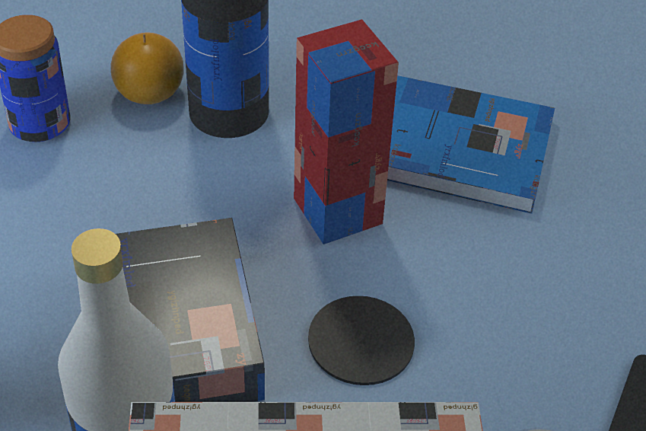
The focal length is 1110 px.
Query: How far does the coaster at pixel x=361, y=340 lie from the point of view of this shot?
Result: 98.8 cm
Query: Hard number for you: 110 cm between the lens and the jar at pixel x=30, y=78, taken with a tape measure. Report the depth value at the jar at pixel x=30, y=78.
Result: 110 cm
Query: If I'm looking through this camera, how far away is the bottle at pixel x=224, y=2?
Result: 104.8 cm
